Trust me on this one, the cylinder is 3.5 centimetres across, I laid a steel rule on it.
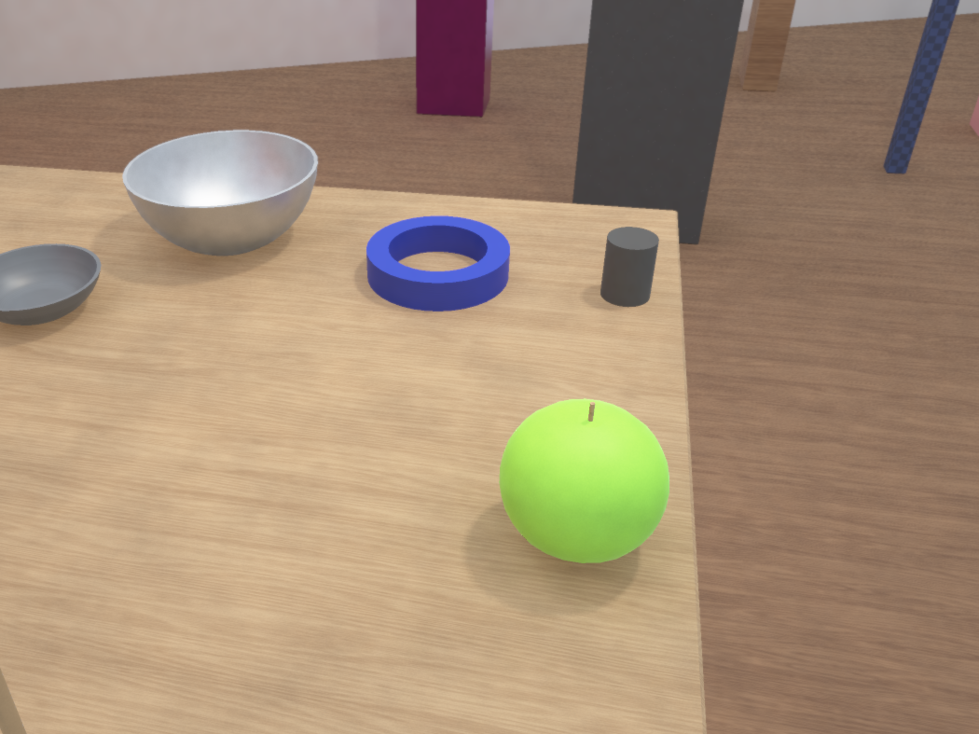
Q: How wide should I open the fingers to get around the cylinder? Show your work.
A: Real span = 3.5 cm, as given
So the width is 3.5 cm.
